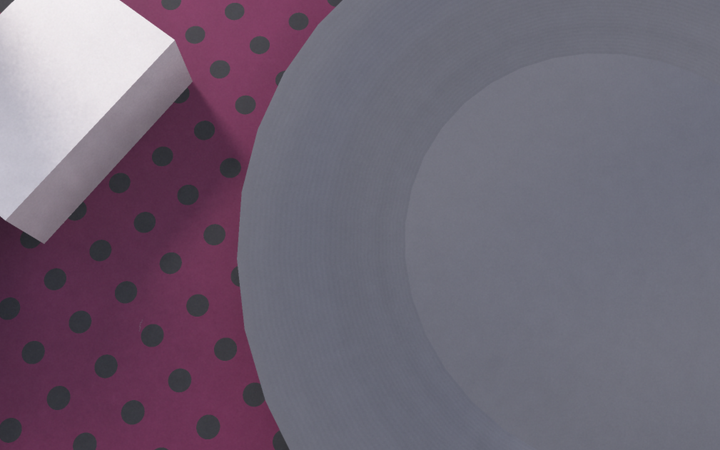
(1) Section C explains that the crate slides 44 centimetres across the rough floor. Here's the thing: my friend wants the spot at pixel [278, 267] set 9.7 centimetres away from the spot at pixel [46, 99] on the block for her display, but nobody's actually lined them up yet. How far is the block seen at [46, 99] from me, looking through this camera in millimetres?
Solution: 194
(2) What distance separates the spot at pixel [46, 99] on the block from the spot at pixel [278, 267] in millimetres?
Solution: 81
